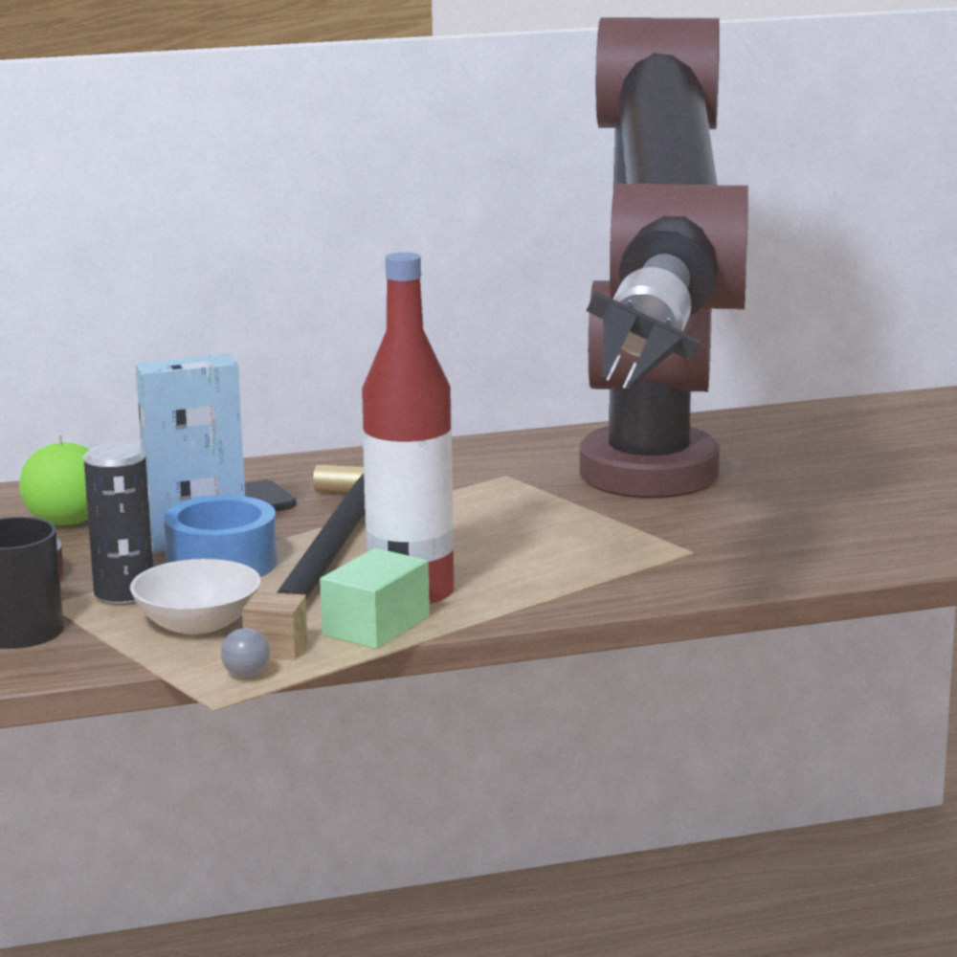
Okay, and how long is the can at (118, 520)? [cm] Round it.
14cm
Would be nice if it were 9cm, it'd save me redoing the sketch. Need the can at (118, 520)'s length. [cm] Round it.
14cm
